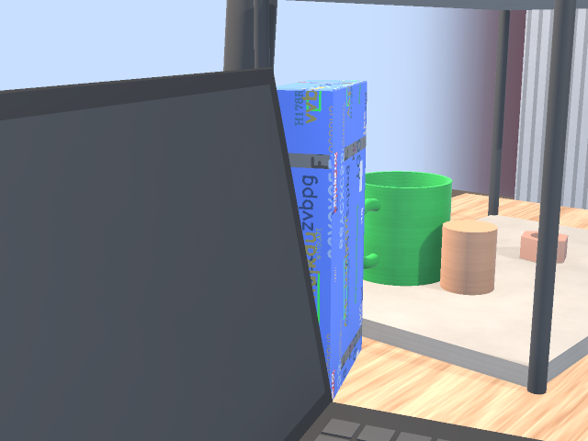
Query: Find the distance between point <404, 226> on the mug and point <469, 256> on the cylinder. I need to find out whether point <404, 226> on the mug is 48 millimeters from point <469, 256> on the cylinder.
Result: Around 56 millimeters, point to point.
